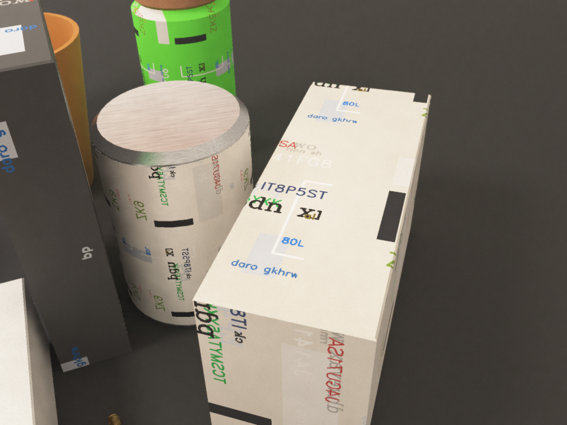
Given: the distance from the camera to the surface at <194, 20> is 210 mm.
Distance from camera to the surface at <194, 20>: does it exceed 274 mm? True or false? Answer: False
